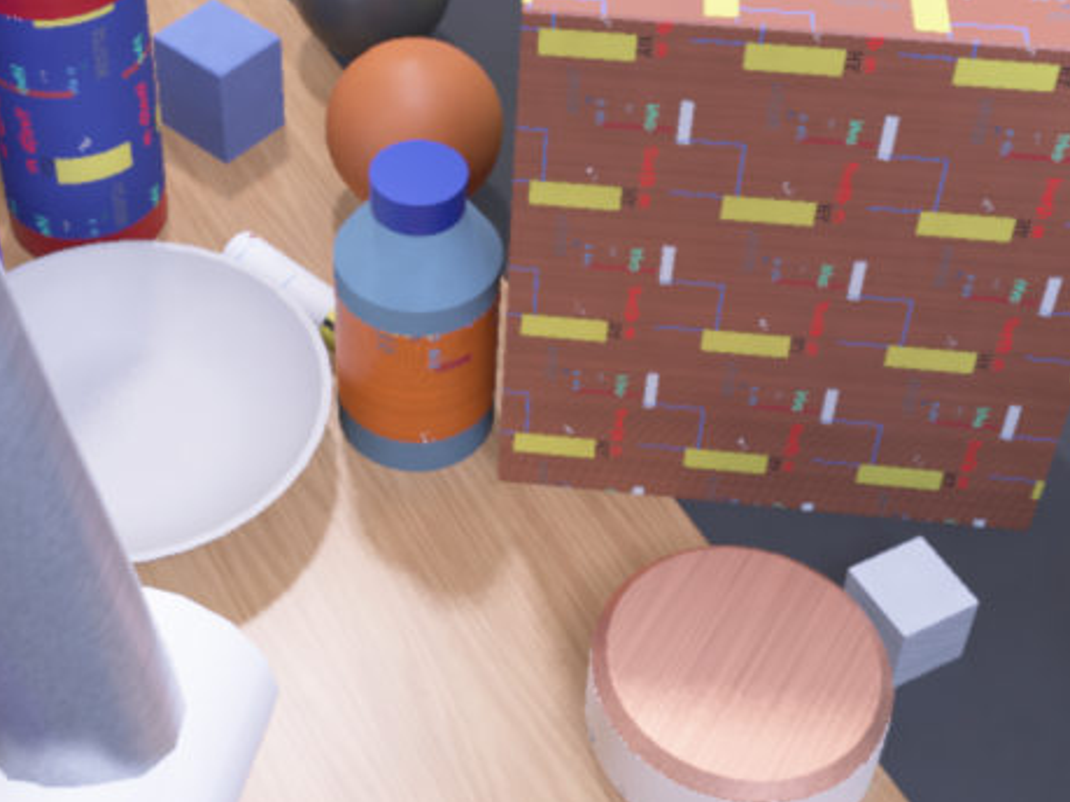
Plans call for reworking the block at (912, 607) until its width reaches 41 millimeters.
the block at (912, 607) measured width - 30 millimeters
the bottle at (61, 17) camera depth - 646 millimeters
